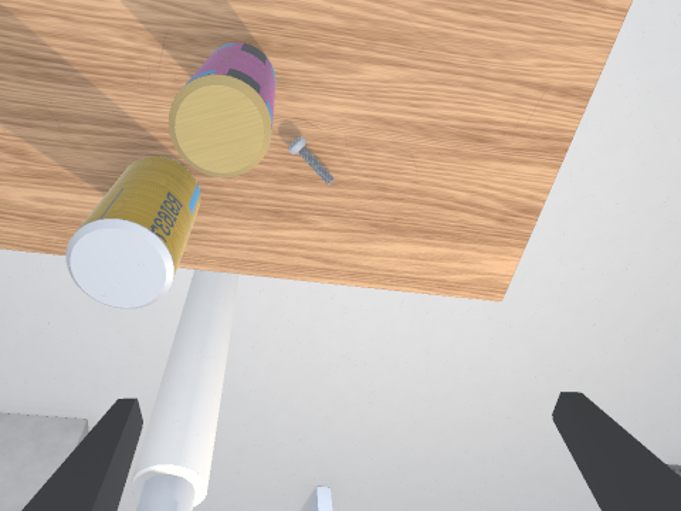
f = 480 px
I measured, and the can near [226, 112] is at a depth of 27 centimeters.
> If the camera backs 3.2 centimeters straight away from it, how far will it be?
It works out to 30.2 centimeters.
